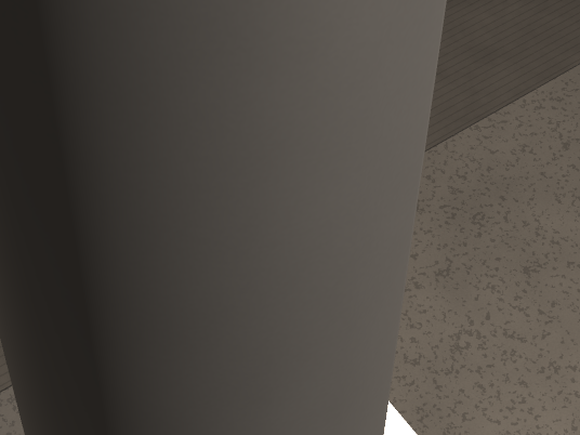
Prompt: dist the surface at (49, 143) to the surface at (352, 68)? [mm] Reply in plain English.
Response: The 3D distance between the surface at (49, 143) and the surface at (352, 68) comes to 33 mm.

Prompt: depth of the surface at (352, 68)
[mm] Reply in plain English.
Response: The camera depth at the surface at (352, 68) is 134 mm.

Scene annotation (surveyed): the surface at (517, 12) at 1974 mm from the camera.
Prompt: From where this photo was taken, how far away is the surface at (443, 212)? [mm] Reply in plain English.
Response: The distance from the camera to the surface at (443, 212) is 607 mm.

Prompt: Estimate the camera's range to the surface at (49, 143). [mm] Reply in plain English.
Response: The surface at (49, 143) sits 138 mm from the camera.

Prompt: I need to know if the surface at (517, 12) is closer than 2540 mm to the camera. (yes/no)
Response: yes

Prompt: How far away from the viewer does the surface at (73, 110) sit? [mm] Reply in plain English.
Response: The depth of the surface at (73, 110) is 132 mm.

